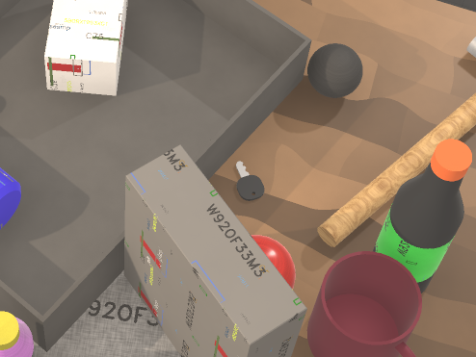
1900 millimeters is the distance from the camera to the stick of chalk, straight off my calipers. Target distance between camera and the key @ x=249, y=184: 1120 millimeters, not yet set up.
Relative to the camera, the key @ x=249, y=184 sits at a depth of 1261 millimeters.
